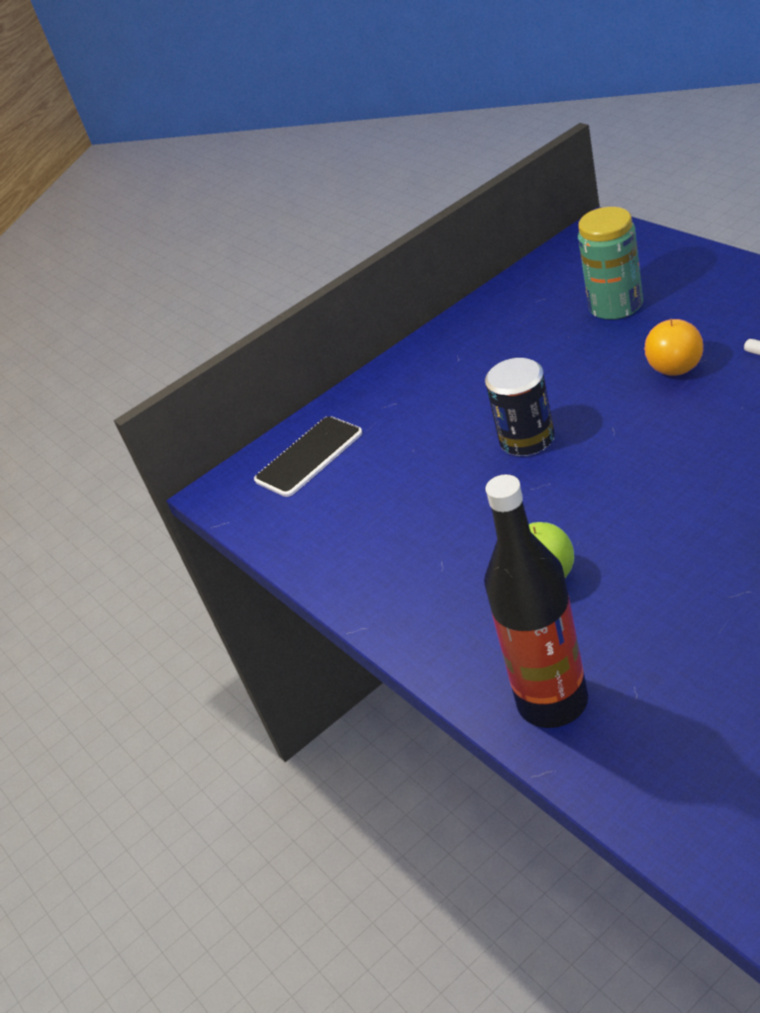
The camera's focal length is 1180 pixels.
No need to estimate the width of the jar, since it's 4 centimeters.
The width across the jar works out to 4 centimeters.
